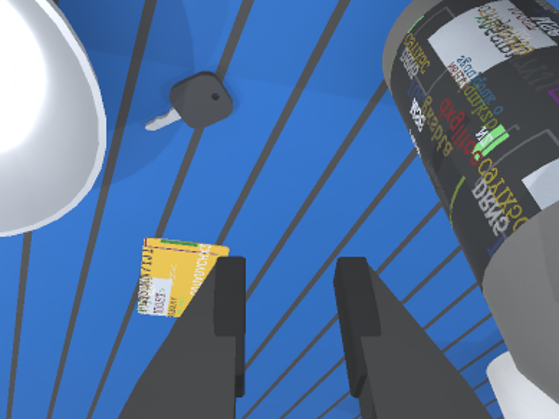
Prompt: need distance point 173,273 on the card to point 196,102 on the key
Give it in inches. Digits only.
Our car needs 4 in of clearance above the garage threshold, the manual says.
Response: 5.4

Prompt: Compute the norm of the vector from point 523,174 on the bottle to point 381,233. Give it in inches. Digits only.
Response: 7.1

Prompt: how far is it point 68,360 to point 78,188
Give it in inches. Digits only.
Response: 9.7

